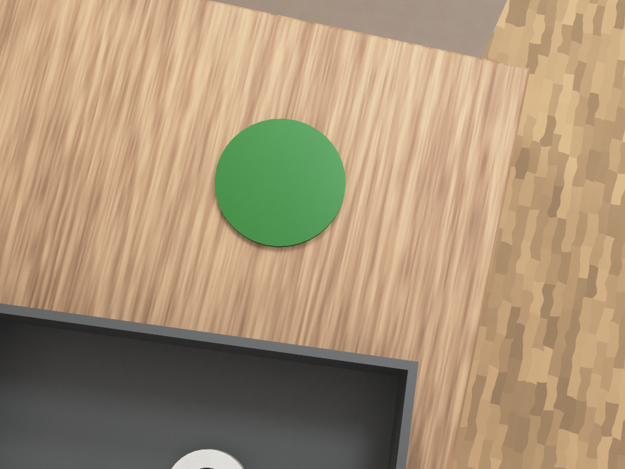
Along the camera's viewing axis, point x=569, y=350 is 1.524 m out.
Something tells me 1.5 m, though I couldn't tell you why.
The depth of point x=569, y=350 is 1.524 m.
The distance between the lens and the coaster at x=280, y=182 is 0.79 m.
